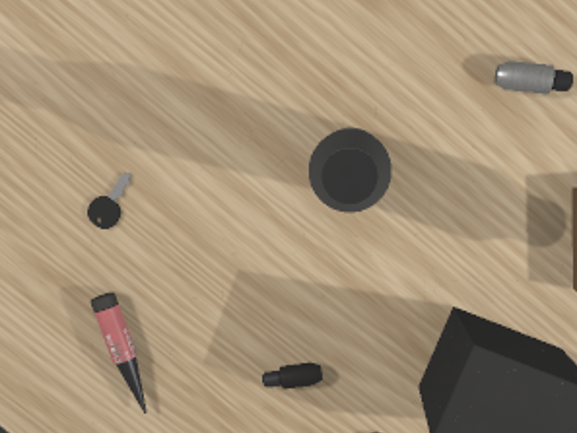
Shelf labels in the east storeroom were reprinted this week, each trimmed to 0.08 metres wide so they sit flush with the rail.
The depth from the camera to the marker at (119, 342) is 0.547 metres.
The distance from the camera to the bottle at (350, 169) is 0.403 metres.
